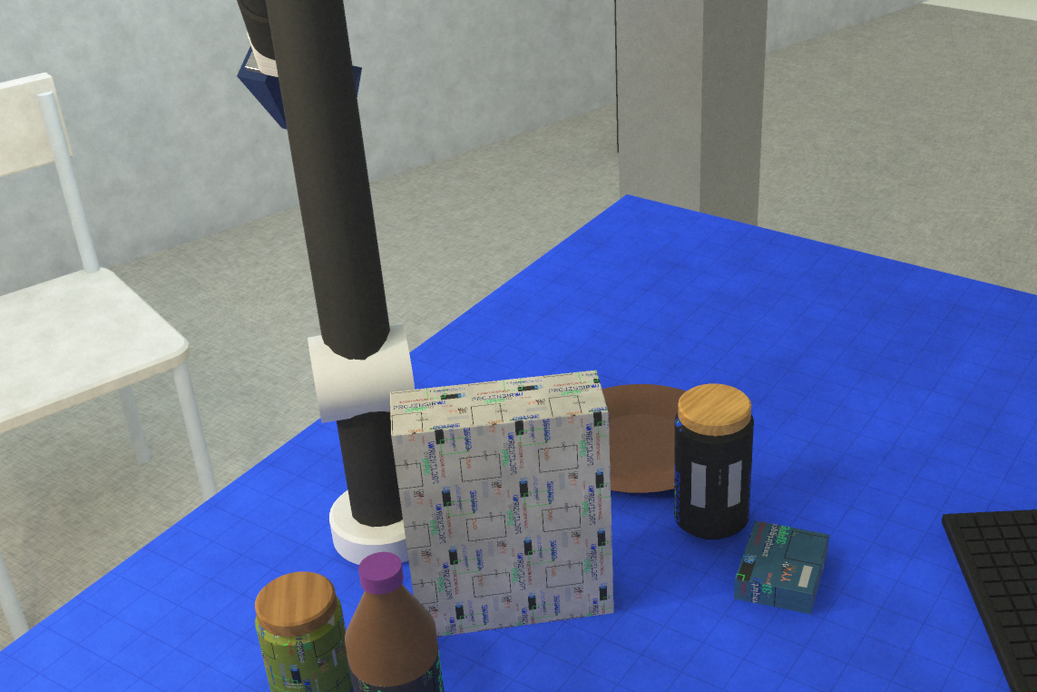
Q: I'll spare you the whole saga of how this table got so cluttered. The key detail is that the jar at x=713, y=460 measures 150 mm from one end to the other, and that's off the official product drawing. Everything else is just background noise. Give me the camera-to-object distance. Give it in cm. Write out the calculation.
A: Real size: about 15.0 cm (given)
Endpoints: (711, 539), (715, 384)
Size in pixels = sqrt((715 - 711)^2 + (539 - 384)^2) = 155 px
Focal length: about 1270 px
Distance from the camera = focal length * real size / size in pixels = 1270 * 15.0 / 155 = 122.9 cm
